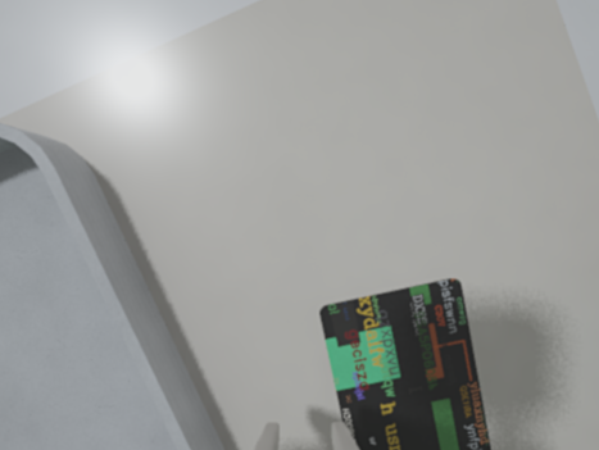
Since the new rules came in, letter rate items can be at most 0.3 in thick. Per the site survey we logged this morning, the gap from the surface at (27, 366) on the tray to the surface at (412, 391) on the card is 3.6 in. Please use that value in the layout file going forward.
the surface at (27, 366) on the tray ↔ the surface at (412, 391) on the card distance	3.6 in
